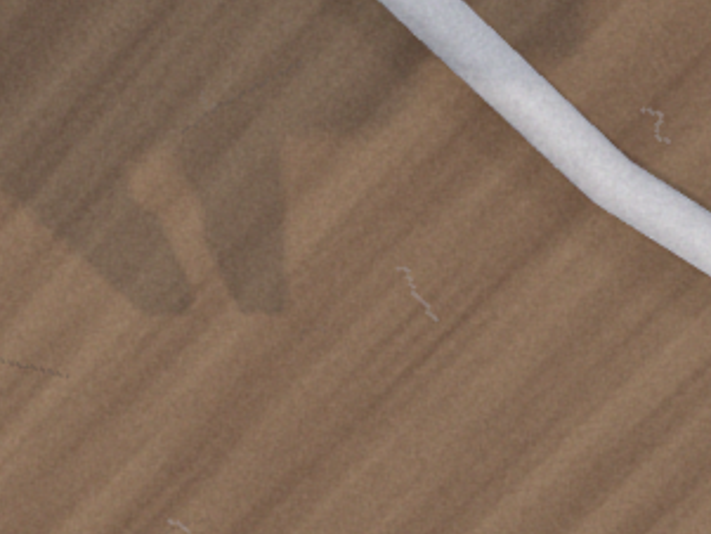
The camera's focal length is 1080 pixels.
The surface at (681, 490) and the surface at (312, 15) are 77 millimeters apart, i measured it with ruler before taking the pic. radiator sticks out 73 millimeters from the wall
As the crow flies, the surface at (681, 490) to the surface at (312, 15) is 77 millimeters.
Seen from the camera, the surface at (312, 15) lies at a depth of 124 millimeters.
